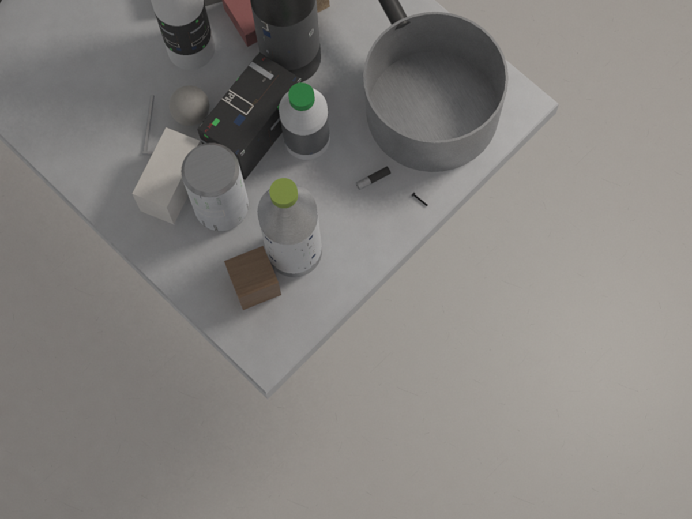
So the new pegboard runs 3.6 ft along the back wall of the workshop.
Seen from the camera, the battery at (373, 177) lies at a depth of 5.3 ft.
